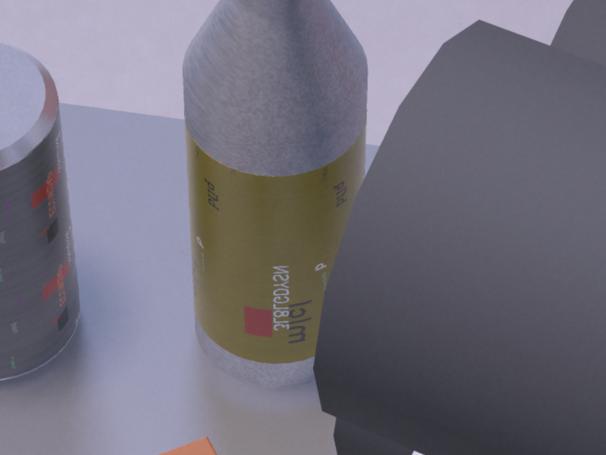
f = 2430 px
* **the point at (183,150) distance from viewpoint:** 39 in
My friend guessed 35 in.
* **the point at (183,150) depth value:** 39 in
